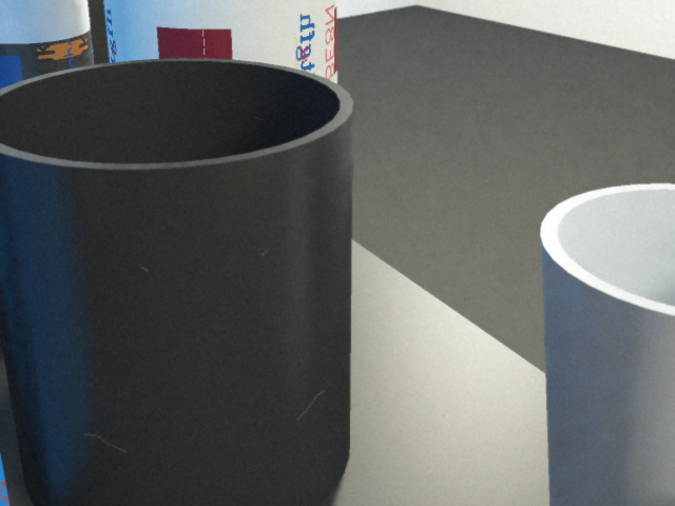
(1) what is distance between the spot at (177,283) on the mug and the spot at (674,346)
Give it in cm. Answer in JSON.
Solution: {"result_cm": 9.6}
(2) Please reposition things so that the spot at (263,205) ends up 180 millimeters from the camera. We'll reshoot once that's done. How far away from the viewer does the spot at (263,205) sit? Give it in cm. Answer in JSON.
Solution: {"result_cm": 19.7}
